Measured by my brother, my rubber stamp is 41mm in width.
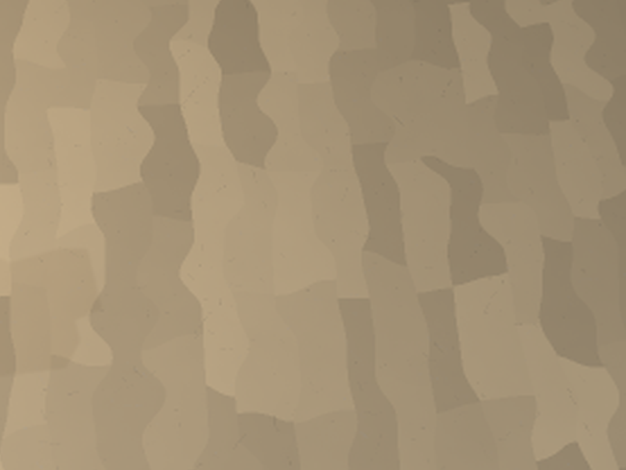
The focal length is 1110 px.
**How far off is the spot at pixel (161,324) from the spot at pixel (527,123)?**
264mm

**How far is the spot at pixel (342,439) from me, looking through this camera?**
580mm from the camera.

